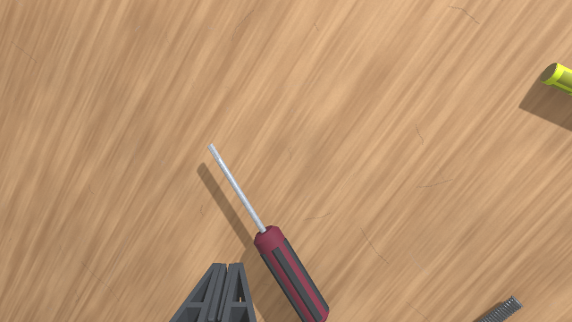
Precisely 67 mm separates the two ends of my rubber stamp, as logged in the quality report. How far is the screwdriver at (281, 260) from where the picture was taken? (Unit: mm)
202
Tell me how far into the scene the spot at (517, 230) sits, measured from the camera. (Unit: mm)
199
